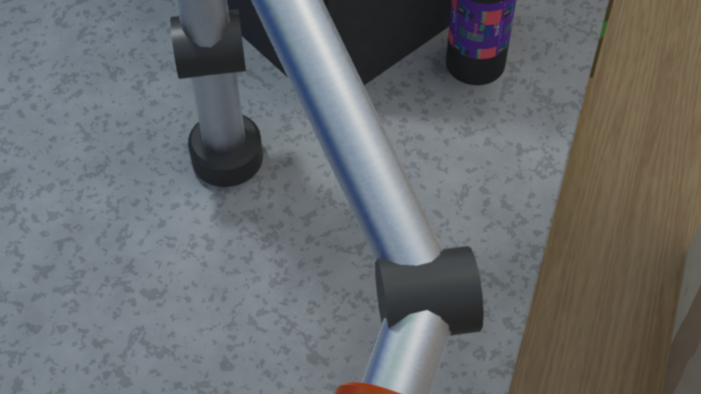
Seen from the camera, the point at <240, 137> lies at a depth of 40.7 inches.
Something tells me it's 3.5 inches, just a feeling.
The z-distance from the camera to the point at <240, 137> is 40.7 inches.
